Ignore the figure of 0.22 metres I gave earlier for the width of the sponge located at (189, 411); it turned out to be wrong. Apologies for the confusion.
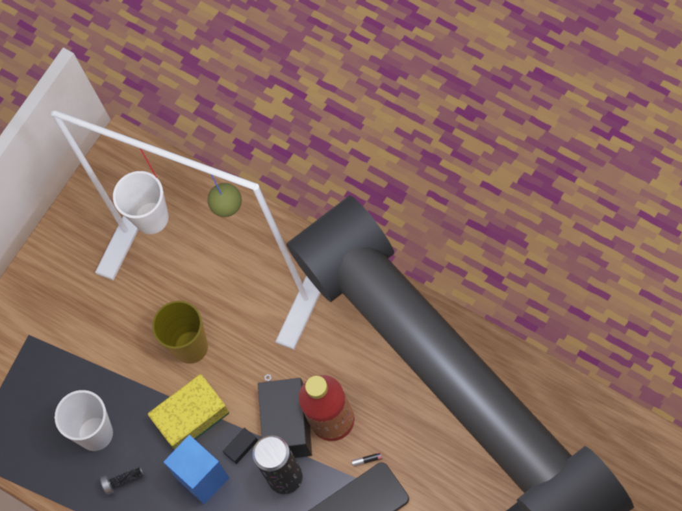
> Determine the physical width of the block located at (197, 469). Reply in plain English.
Width-wise, the block located at (197, 469) comes in at 0.06 metres.
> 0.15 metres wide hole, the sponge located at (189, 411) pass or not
yes
